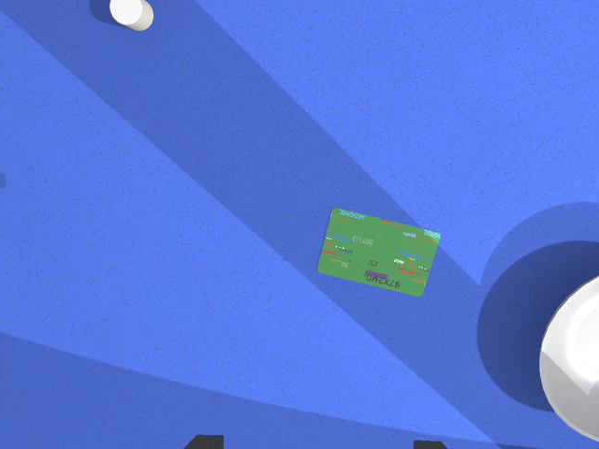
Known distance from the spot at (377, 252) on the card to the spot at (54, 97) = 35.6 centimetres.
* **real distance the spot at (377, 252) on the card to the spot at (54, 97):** 35.6 centimetres
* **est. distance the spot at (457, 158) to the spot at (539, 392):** 26.9 centimetres
